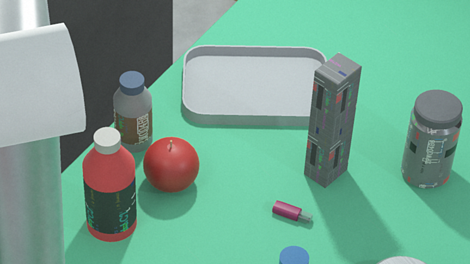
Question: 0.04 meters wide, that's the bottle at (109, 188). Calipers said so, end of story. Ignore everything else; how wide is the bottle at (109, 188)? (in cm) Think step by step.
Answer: Actual size ≈ 4.0 cm, as given
Answer: 4.0 cm
